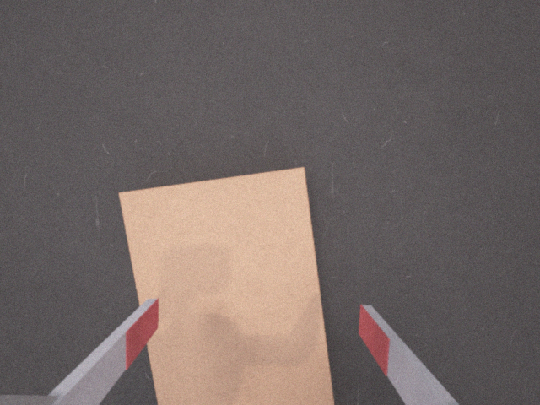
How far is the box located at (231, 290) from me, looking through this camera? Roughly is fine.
20 cm
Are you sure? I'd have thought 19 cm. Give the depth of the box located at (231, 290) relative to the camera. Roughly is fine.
20 cm
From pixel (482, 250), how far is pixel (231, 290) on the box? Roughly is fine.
21 cm
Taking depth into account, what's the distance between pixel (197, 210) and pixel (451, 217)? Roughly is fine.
21 cm
